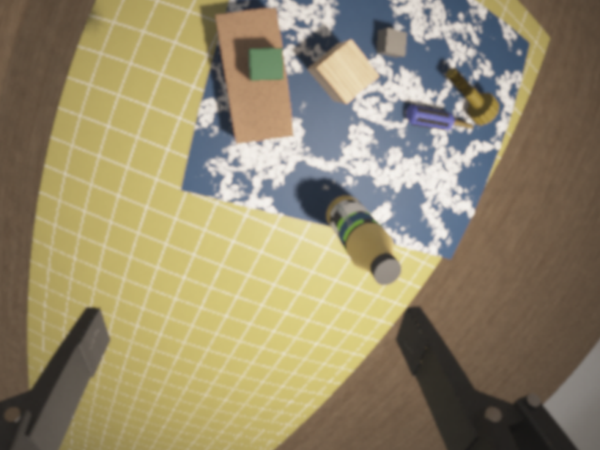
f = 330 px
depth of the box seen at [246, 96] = 331 mm
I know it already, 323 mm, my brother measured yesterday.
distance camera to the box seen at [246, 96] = 323 mm
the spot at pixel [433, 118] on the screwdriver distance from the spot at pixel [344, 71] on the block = 139 mm
